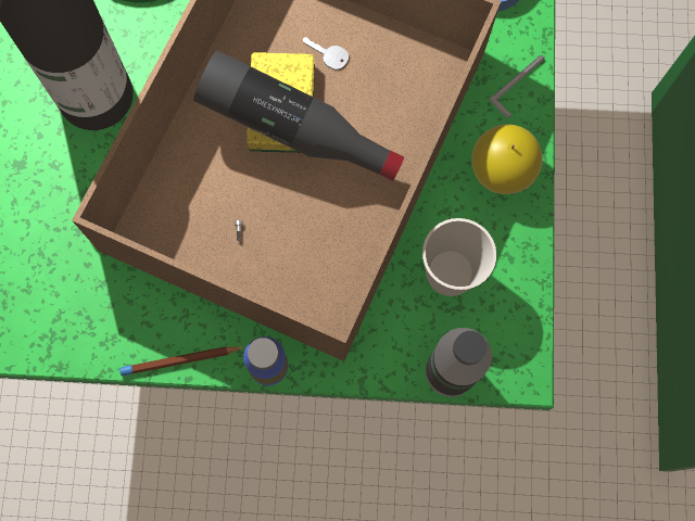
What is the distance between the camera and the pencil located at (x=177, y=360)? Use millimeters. approx. 1083 millimetres
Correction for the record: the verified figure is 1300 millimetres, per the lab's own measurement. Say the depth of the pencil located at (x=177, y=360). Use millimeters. 1300 millimetres
